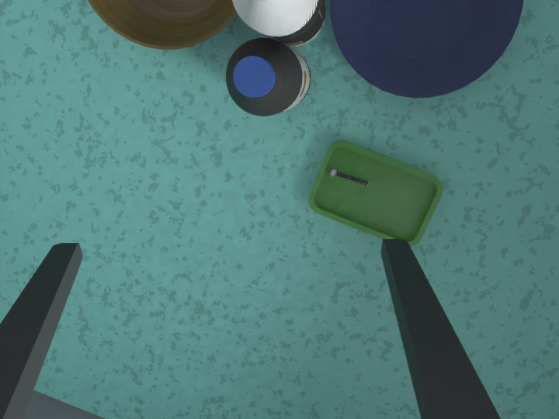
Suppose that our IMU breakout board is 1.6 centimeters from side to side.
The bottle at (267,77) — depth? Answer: 38.6 centimeters.
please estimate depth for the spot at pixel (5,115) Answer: 58.1 centimeters.
